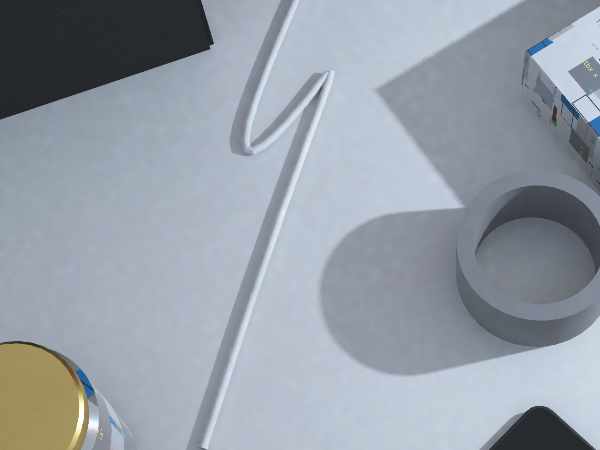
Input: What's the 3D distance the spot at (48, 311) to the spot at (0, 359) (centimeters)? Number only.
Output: 15
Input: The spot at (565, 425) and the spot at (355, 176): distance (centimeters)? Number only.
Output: 21
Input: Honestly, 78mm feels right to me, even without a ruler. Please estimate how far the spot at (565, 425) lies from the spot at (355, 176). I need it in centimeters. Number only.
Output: 21
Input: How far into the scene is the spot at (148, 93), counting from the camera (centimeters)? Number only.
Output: 92.7
